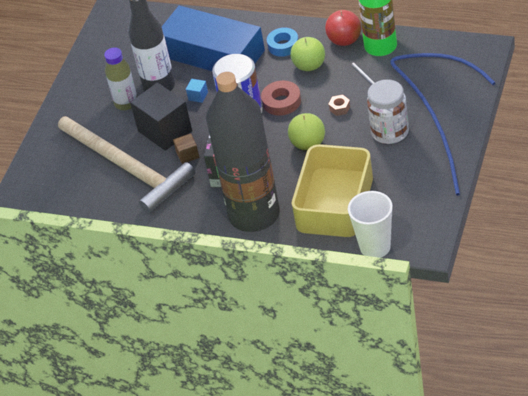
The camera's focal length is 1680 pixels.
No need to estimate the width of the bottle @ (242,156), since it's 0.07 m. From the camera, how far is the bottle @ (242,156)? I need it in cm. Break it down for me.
Actual size: about 7.0 cm (as stated)
Edges: (214, 156), (267, 146)
Size in pixels = sqrt((267 - 214)^2 + (156 - 146)^2) = 54 px
Depth = focal length * actual size / size in pixels = 1680 * 7.0 / 54 = 217.8 cm
